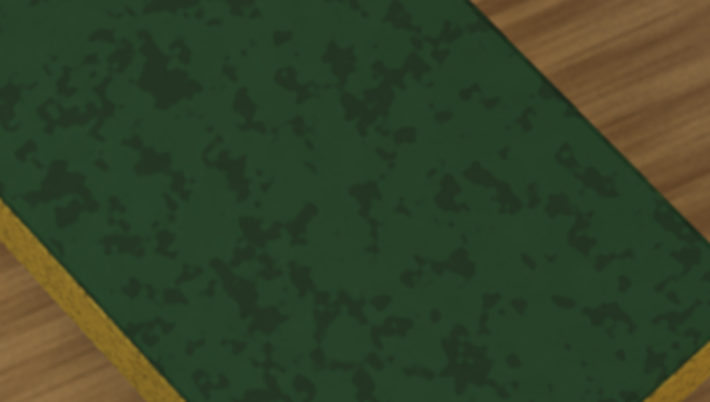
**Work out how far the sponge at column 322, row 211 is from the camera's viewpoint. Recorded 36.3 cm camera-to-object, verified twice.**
36.3 cm

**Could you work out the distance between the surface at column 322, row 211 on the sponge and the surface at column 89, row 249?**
2.8 cm

